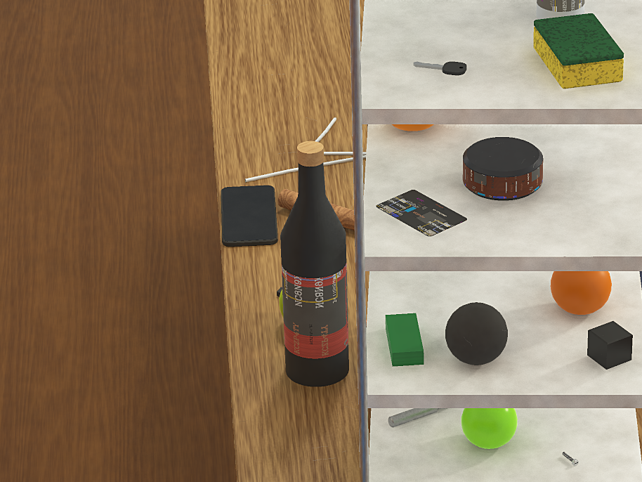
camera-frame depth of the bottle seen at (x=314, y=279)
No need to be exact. 2.8 m from the camera.
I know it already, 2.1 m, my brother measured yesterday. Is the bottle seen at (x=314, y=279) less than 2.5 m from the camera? yes
